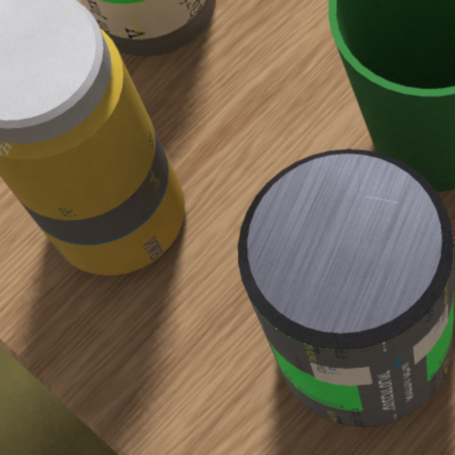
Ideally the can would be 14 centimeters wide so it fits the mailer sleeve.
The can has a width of 7.1 centimeters.
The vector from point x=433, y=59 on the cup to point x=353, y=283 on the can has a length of 16.6 centimeters.
